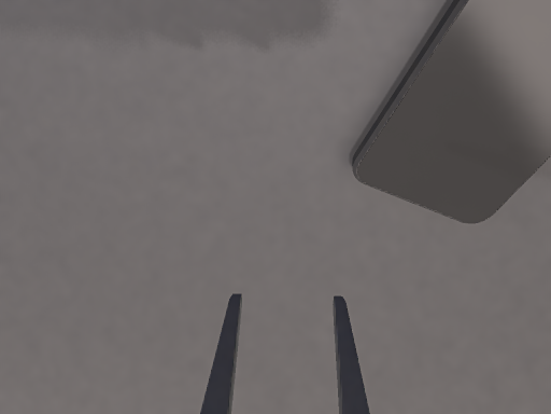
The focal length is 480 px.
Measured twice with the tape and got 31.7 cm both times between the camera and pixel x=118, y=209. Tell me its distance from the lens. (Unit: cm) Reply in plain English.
Depth: 31.7 cm.
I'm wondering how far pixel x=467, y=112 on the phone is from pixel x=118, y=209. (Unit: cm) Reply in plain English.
It comes to 21.9 cm.
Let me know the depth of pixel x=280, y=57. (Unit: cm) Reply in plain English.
It's 24.1 cm away.
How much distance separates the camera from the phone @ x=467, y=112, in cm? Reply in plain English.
24.2 cm.
